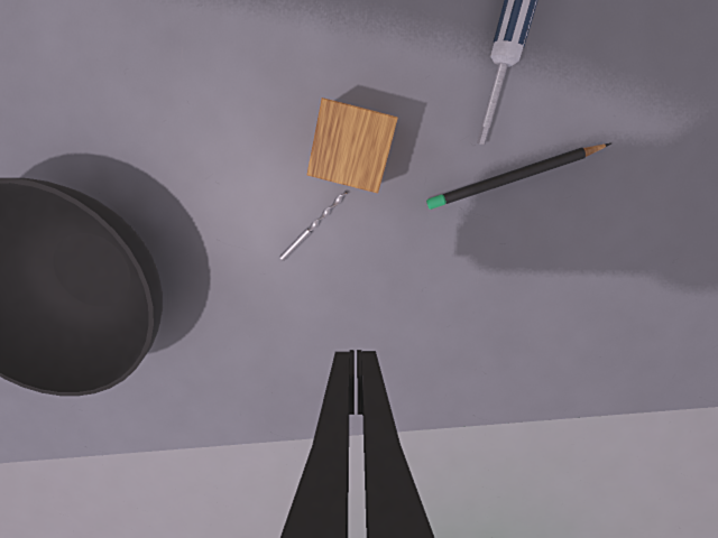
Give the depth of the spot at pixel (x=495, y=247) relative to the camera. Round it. 27 centimeters.
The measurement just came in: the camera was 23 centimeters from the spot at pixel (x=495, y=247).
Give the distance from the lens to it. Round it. That's 23 centimeters.
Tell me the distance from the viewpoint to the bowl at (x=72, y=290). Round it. The depth is 25 centimeters.
